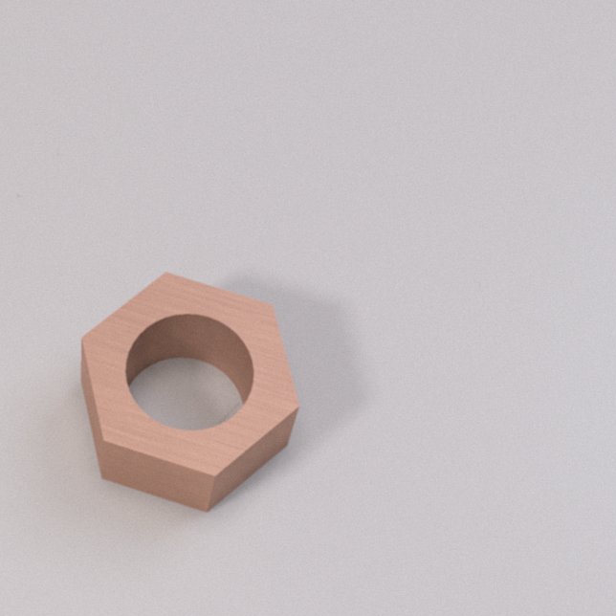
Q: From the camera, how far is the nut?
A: 355 mm
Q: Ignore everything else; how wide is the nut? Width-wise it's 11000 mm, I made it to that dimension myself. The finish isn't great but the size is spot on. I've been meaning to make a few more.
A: It looks closer to 43 mm, so I'd double-check that 11000 mm.
